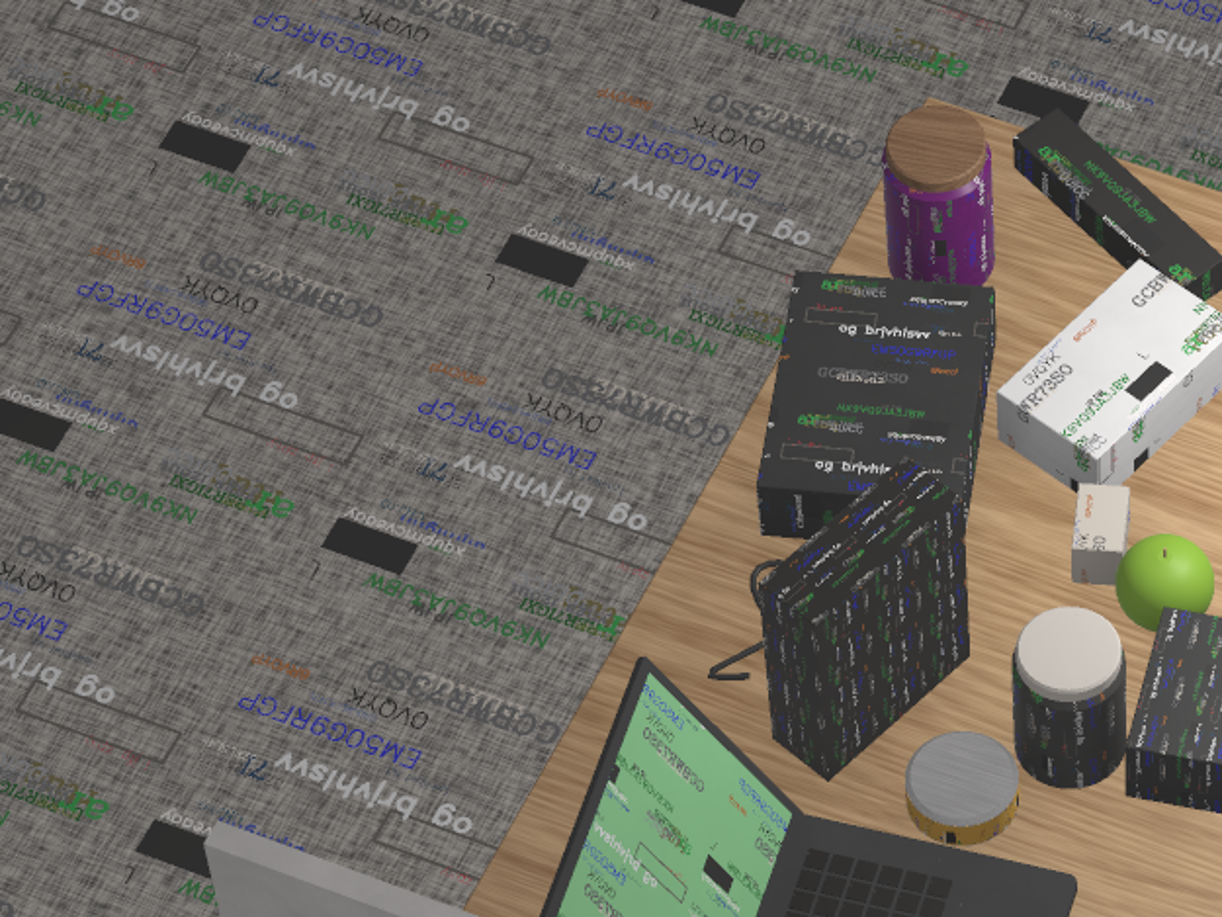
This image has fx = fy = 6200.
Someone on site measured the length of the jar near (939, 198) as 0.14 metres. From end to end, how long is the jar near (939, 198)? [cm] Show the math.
True size = 14.0 cm (from the question)
So the length is 14.0 cm.
